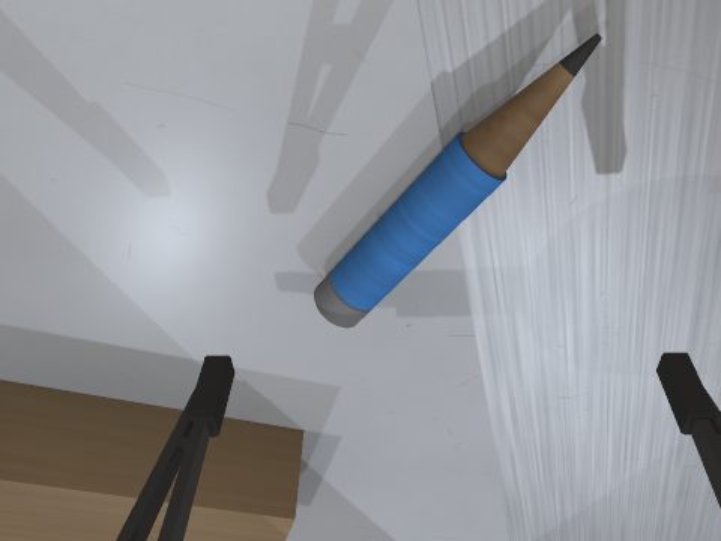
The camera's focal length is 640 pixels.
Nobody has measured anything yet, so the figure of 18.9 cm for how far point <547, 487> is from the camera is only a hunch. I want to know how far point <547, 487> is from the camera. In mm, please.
256 millimetres
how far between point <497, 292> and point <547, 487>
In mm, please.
114 millimetres
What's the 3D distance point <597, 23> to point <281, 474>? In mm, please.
164 millimetres
